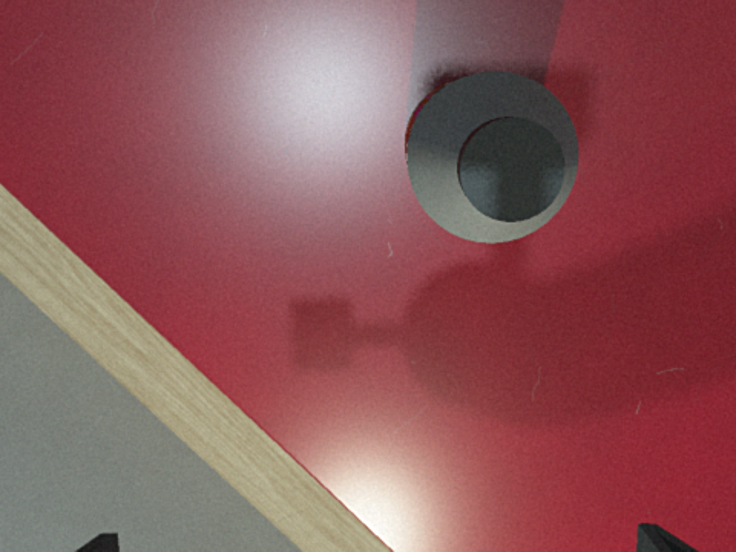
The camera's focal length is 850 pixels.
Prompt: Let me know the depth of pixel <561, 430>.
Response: around 0.436 metres

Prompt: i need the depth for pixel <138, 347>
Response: around 1.079 metres

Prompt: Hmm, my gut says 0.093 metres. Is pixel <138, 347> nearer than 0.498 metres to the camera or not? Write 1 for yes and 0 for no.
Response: 0

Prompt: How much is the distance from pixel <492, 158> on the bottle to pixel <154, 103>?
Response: around 0.223 metres

